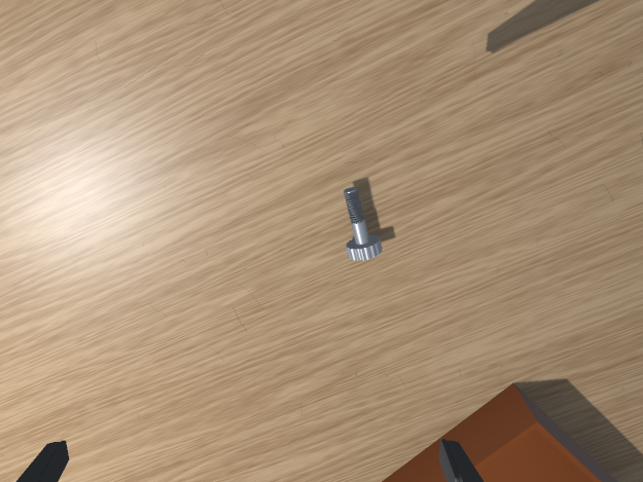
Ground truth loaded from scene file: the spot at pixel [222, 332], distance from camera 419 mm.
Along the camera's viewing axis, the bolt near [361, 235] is 377 mm out.
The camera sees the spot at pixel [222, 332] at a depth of 419 mm.
